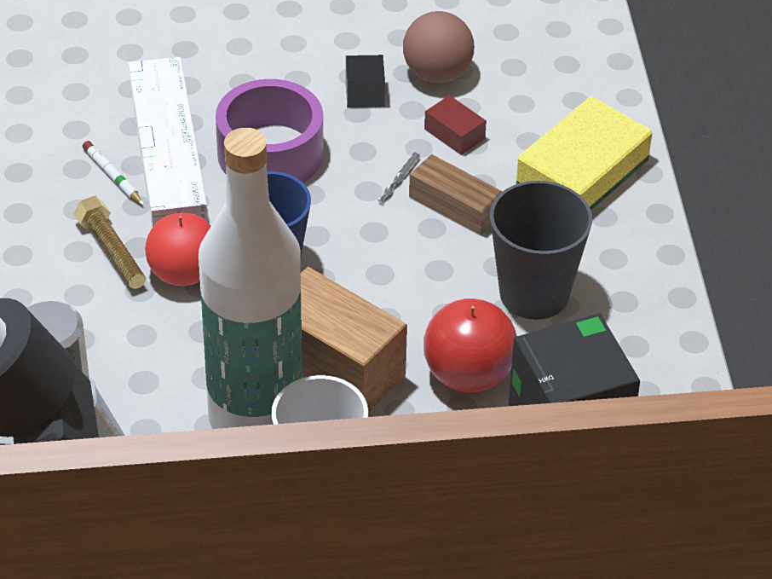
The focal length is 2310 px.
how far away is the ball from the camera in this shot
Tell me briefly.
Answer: Relative to the camera, the ball sits at a depth of 2.11 m.
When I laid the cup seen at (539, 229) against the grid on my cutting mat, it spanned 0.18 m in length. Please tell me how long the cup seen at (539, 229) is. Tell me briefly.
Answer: The longest visible dimension of the cup seen at (539, 229) is 0.18 m.
